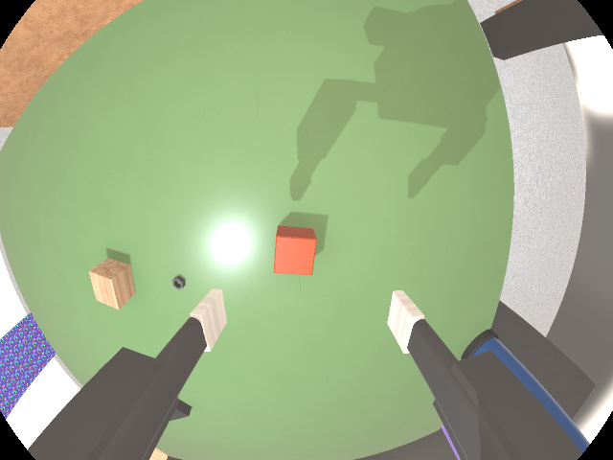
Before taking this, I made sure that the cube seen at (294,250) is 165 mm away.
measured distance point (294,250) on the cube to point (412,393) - 373 mm
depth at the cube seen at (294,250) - 165 mm
